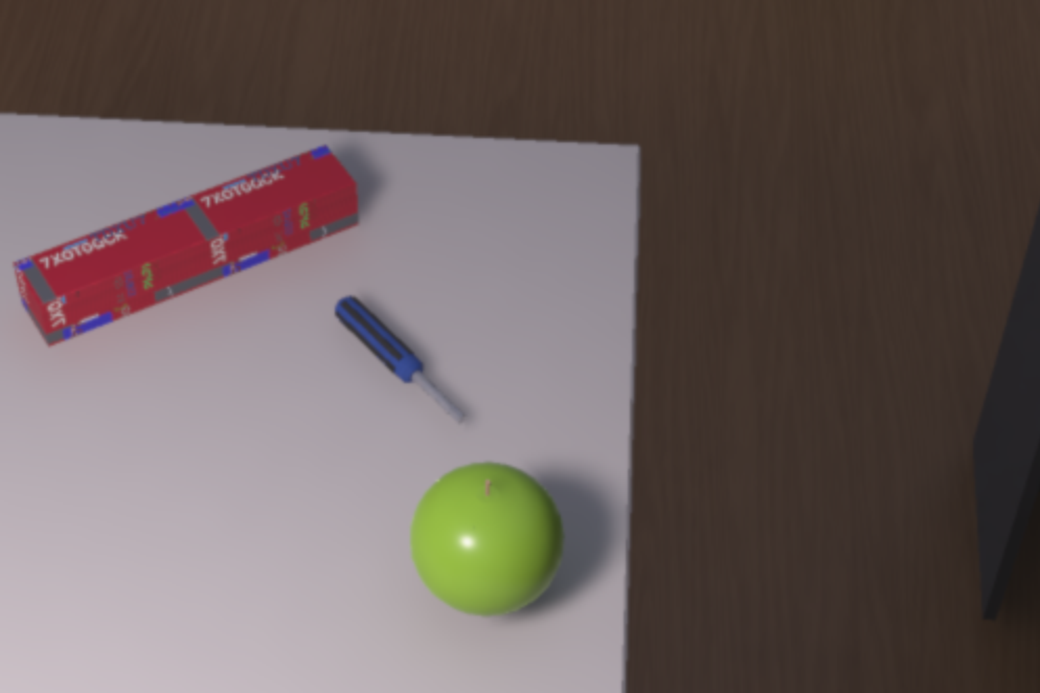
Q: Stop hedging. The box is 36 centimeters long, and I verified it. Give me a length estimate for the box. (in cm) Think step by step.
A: Physical span ≈ 36.0 cm (given)
There's nothing to calculate: the length is 36.0 cm.
